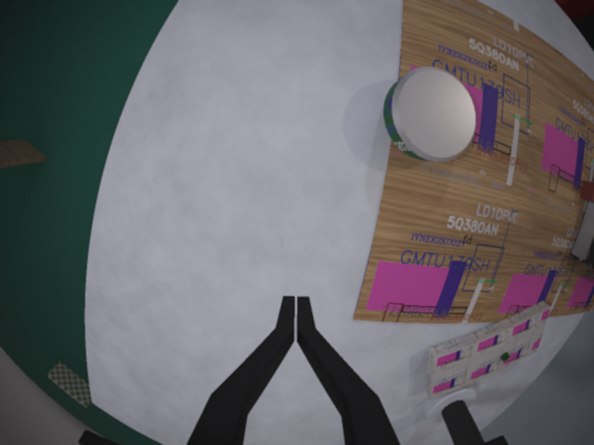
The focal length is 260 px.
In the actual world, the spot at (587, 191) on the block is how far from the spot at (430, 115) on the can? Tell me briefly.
roughly 308 mm
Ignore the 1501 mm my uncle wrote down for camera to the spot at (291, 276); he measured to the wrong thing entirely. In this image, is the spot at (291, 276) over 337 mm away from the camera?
No
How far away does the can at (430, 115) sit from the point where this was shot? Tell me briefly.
Depth: 188 mm.
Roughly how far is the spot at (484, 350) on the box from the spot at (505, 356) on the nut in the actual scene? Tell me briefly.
About 48 mm.
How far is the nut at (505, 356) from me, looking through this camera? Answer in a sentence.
Its depth is about 263 mm.
